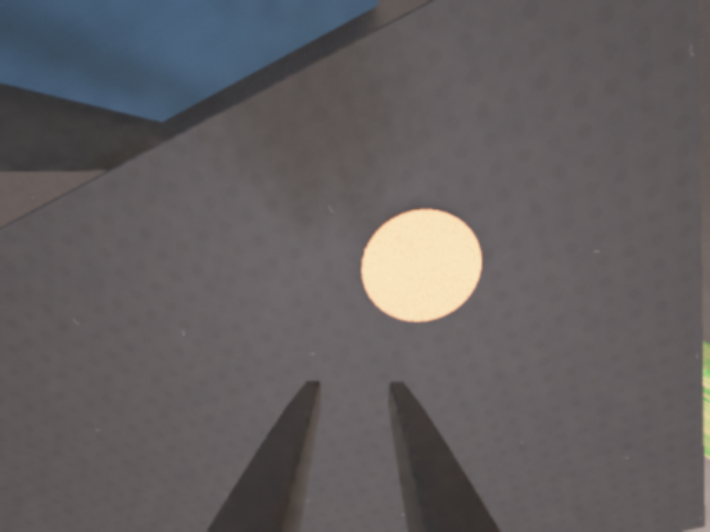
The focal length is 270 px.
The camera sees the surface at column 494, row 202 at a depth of 210 mm.
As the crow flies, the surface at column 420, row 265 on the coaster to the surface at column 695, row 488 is 435 mm.
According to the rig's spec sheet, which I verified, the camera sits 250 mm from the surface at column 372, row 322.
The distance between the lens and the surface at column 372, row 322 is 250 mm.
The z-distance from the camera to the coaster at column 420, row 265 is 227 mm.
